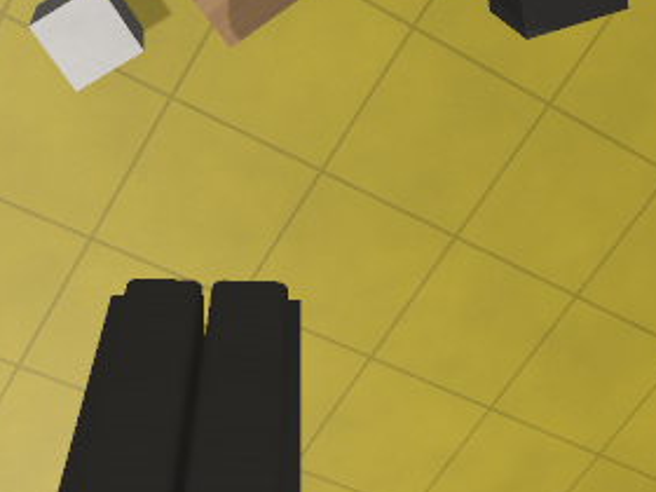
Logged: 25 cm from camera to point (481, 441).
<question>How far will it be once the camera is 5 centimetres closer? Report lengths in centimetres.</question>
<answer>Going by the figure you gave, it's 20 centimetres.</answer>
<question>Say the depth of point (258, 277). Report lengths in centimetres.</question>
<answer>21.3 centimetres from the camera.</answer>
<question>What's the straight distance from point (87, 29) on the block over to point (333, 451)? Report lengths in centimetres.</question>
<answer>I get 12.9 centimetres.</answer>
